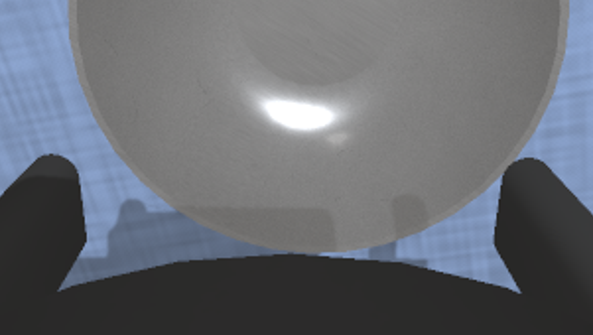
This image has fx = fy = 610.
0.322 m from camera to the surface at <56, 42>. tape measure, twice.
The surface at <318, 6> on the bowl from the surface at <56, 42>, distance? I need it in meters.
0.141 m
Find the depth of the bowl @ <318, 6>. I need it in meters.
0.303 m
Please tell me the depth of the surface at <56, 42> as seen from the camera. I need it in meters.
0.322 m
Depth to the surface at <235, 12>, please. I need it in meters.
0.306 m
